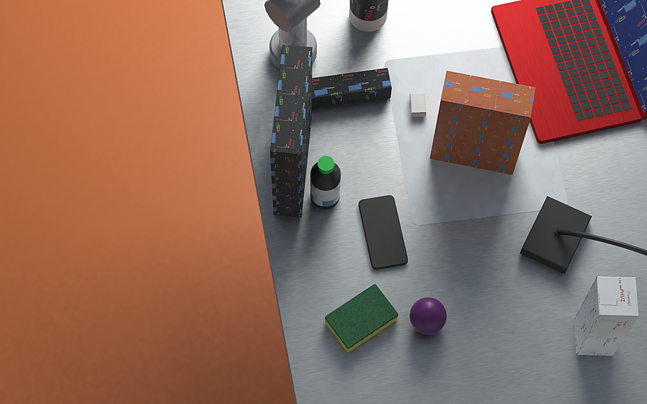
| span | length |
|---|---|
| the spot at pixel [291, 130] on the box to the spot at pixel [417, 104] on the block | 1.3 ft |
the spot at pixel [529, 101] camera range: 8 ft.
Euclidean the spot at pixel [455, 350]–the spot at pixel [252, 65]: 2.3 ft.
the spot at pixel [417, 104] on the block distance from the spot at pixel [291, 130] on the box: 1.3 ft.
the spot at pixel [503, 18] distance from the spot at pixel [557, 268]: 1.8 ft.
